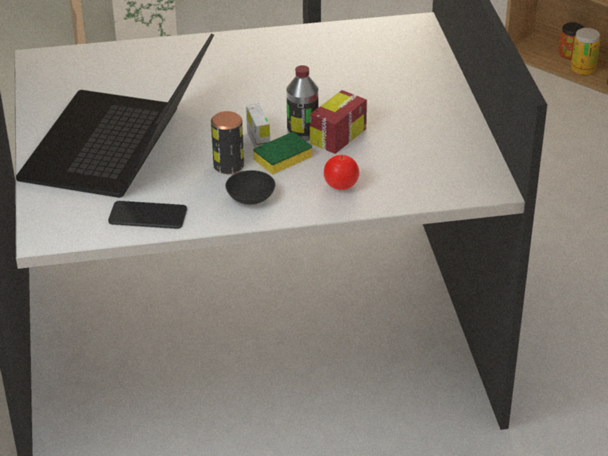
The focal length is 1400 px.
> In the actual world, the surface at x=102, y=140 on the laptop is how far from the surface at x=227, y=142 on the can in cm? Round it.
31
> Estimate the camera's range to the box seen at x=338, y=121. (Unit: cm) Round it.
298
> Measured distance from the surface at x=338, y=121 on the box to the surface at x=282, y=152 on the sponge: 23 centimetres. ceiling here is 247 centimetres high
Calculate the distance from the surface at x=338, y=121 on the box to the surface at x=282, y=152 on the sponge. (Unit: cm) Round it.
23
